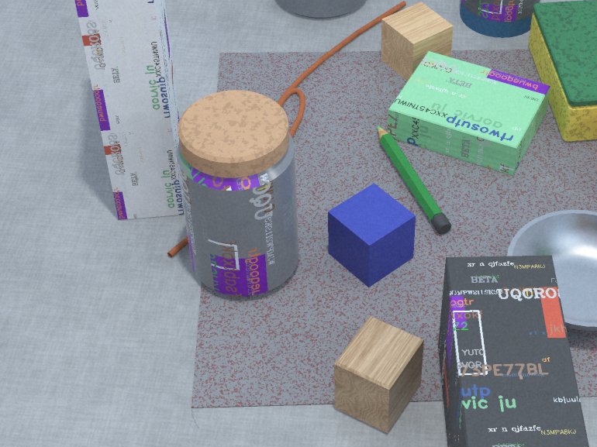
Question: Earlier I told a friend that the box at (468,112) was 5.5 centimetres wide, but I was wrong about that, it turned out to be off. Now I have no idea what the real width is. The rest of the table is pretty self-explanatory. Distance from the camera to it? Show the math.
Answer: Real size ~ 9.6 cm
Endpoints: (401, 90), (536, 132)
Size in pixels = sqrt((536 - 401)**2 + (132 - 90)**2) = 141 px
Focal length ~ 1180 px
Depth = focal length * real size / size in pixels = 1180 * 9.6 / 141 = 80.3 cm
